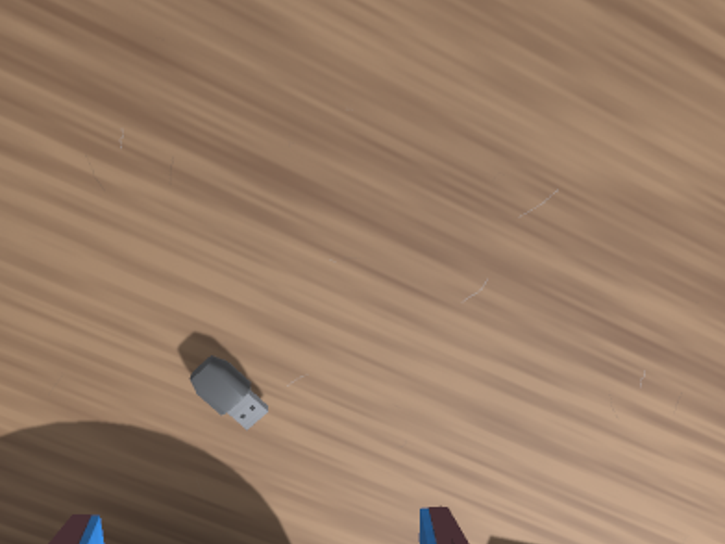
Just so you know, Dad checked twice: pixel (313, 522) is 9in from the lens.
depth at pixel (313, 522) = 9in
